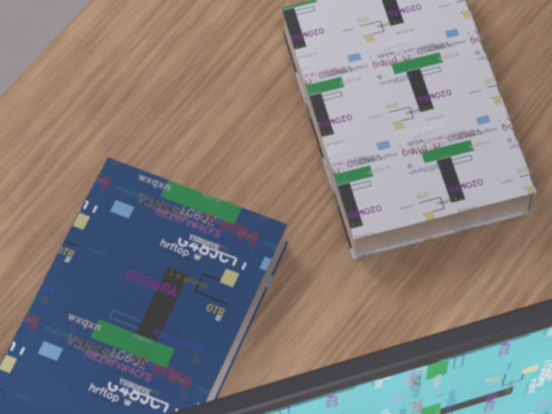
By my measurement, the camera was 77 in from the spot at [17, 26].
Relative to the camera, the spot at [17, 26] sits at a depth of 77 in.
